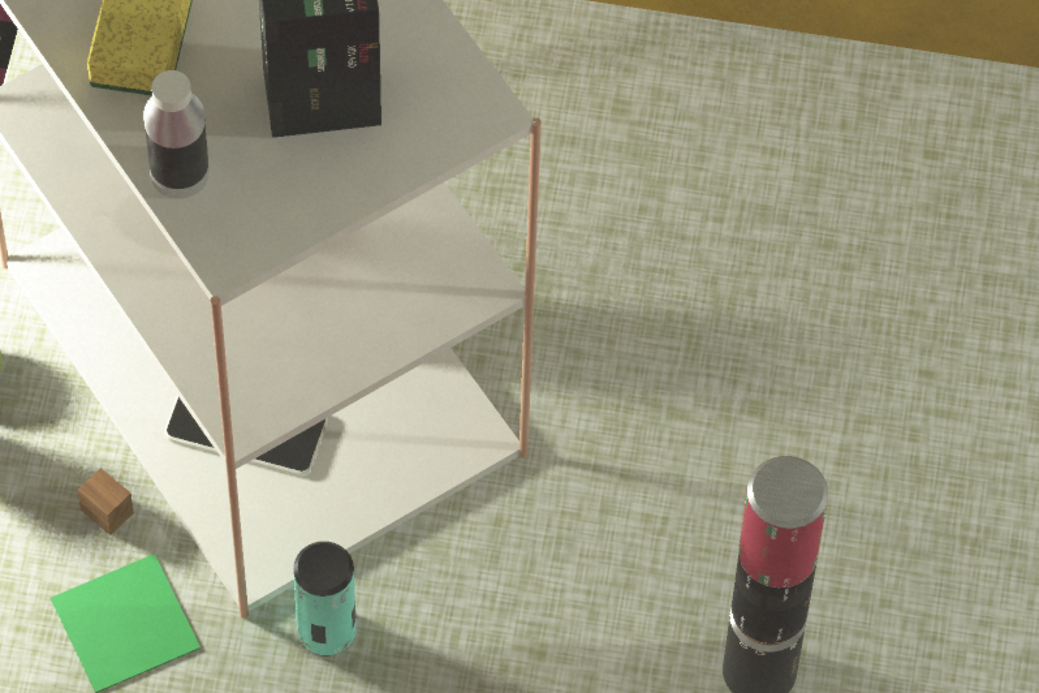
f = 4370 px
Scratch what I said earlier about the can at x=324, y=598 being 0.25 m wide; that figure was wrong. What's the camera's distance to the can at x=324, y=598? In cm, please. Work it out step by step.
Actual span ≈ 5.1 cm
Opposite edges: (296, 599), (354, 596)
Apparent span = sqrt((354 - 296)^2 + (599 - 596)^2) = 58 px
Distance = focal length * actual span / apparent span = 4370 * 5.1 / 58 = 384.3 cm
